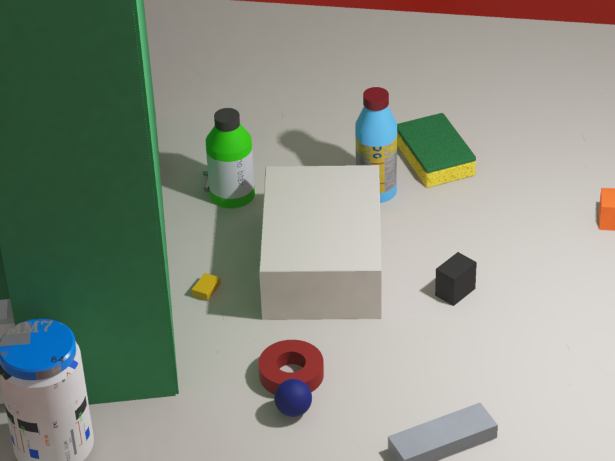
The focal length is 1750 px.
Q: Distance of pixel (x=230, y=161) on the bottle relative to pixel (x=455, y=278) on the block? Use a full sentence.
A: The straight-line distance between pixel (x=455, y=278) on the block and pixel (x=230, y=161) on the bottle is 1 foot.
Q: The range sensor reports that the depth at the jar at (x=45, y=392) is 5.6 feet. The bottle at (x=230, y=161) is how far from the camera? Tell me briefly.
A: The depth at the bottle at (x=230, y=161) is 6.8 feet.
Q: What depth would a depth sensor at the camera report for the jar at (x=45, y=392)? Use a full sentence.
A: In camera coordinates, the jar at (x=45, y=392) has a depth of 5.6 feet.
